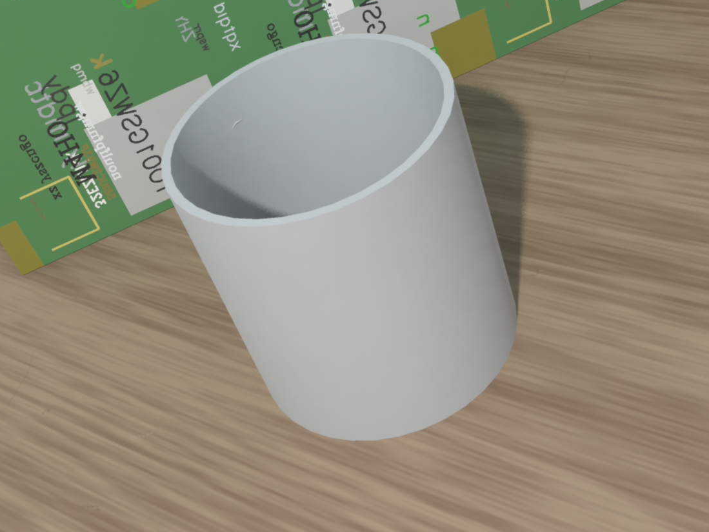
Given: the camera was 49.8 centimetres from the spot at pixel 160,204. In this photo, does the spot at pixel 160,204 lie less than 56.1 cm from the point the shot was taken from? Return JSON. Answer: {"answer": true}
